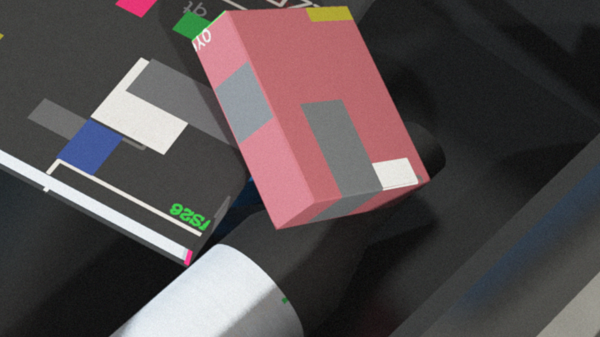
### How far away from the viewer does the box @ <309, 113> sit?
0.613m

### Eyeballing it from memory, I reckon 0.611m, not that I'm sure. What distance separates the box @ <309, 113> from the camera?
0.613m

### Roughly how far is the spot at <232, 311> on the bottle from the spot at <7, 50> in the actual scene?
0.152m

